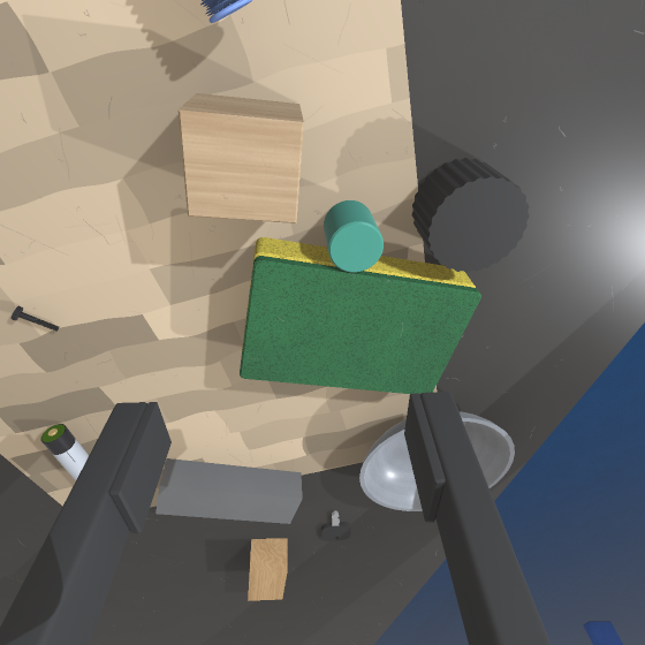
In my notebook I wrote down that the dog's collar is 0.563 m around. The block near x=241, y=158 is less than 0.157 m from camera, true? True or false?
true
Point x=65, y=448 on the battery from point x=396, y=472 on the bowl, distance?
0.218 m
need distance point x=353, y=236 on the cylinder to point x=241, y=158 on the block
0.054 m
